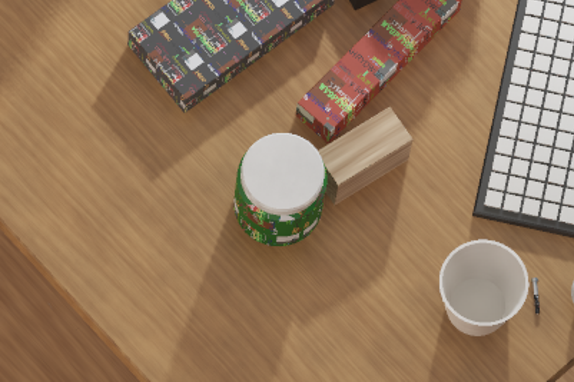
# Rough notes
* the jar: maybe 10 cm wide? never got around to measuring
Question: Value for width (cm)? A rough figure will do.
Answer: 8 cm.

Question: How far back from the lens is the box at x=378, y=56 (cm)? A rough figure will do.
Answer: 460 cm.

